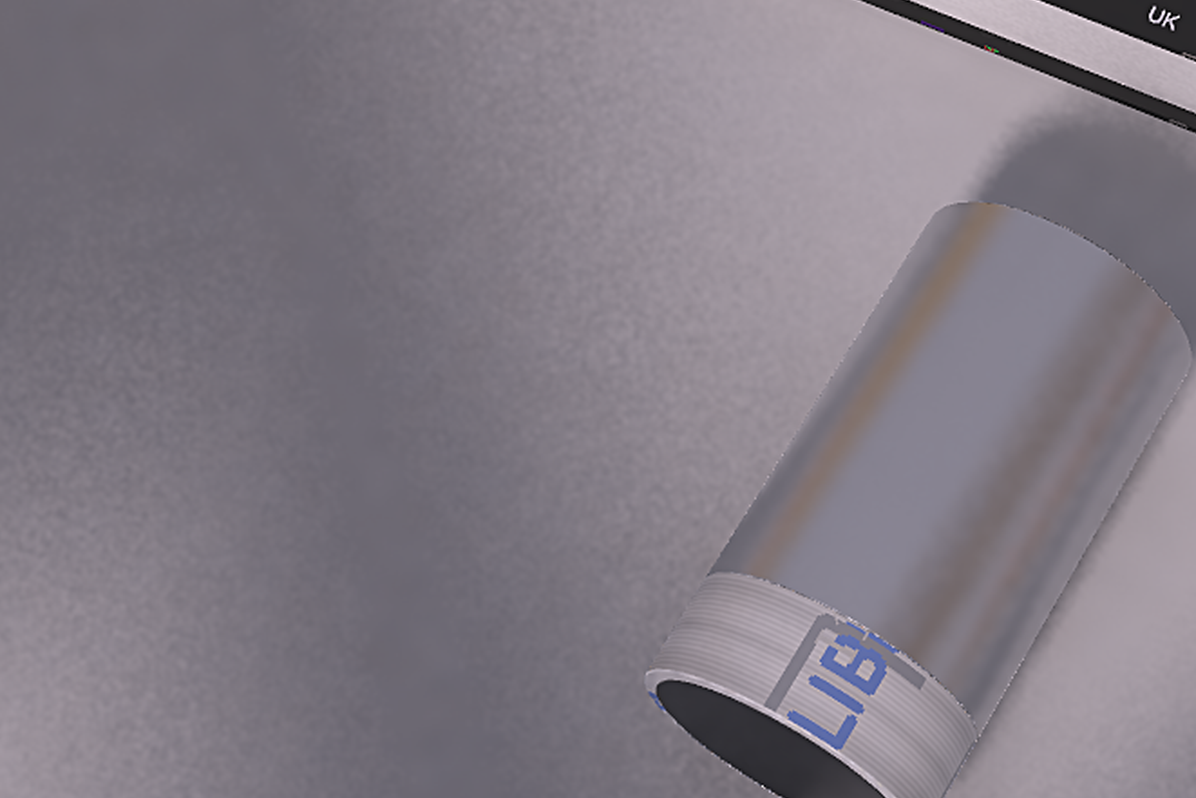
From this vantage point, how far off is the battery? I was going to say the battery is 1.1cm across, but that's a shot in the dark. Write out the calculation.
Physical size ≈ 3.2 cm
Endpoints: (794, 438), (1061, 591)
Apparent size = sqrt((1061 - 794)^2 + (591 - 438)^2) = 308 px
Focal length ≈ 2600 px
Depth = focal length * physical size / apparent size = 2600 * 3.2 / 308 = 27.0 cm
